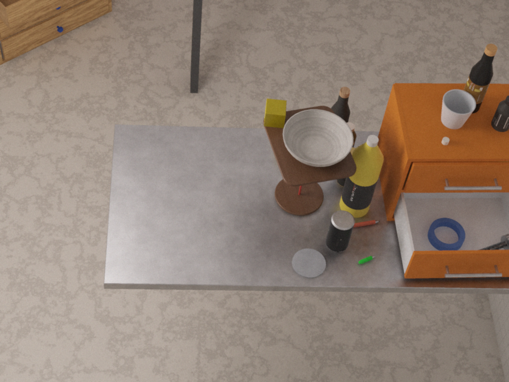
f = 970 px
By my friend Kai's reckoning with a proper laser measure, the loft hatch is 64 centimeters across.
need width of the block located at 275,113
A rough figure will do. Around 6 centimeters across.
